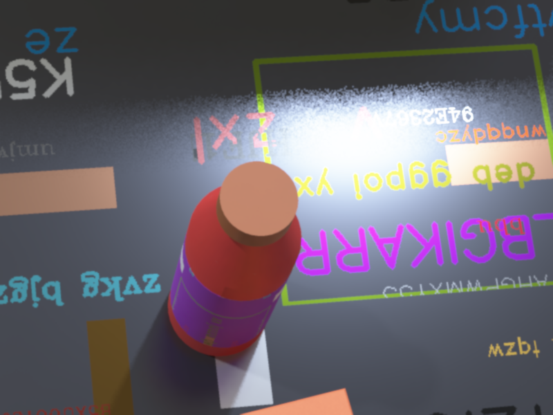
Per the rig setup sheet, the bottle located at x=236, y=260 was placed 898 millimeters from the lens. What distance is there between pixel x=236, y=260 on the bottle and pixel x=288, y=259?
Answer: 31 millimeters
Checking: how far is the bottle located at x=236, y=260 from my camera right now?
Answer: 898 millimeters
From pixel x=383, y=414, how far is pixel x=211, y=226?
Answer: 200 millimeters
